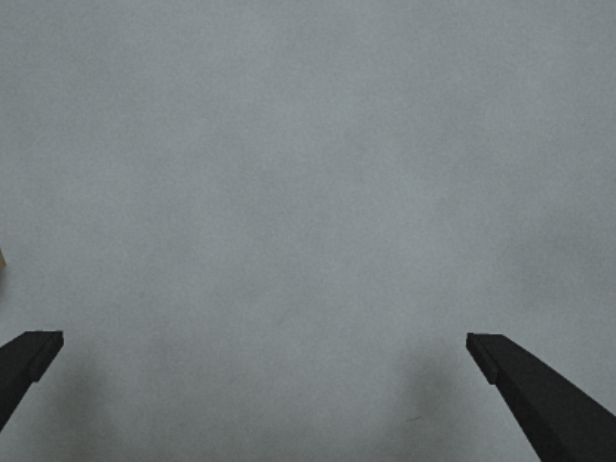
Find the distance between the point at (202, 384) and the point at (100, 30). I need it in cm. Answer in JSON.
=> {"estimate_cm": 11.7}
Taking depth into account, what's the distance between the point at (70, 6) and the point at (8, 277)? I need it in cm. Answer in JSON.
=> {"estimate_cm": 8.7}
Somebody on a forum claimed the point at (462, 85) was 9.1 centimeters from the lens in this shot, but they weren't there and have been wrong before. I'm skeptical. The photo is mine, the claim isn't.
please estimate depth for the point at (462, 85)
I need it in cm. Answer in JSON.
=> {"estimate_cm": 17.5}
